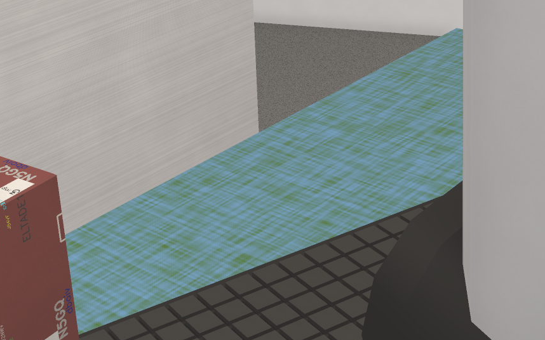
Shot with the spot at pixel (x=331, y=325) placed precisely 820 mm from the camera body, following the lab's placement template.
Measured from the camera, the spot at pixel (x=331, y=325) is 820 mm away.
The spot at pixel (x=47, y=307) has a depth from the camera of 551 mm.
